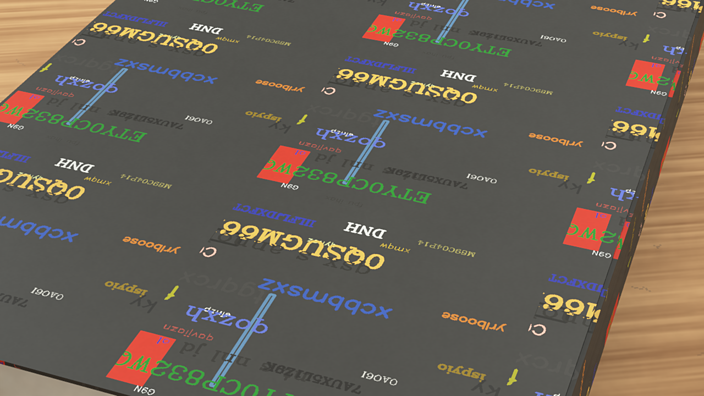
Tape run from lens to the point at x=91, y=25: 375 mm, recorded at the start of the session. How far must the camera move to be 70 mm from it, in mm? 305 mm
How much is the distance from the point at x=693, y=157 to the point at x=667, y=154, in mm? Roughly 7 mm
